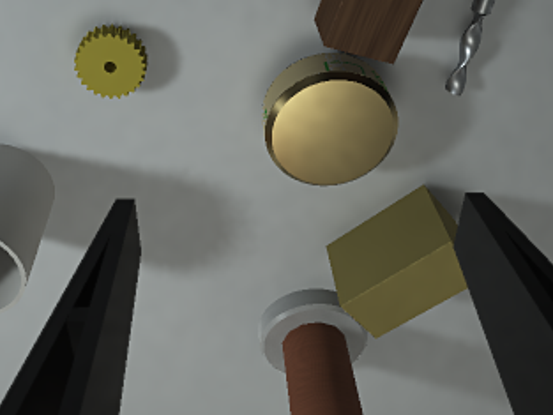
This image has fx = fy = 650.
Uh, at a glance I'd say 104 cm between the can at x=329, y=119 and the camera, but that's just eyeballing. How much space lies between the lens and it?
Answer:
Roughly 41 cm
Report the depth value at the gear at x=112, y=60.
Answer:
Roughly 39 cm
